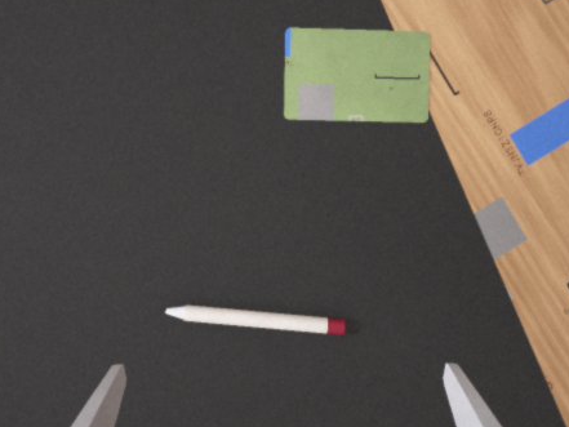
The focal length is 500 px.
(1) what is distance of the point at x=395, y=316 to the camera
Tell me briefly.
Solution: 30.1 centimeters, roughly.
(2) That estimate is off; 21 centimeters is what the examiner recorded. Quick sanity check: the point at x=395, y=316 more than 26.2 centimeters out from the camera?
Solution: no
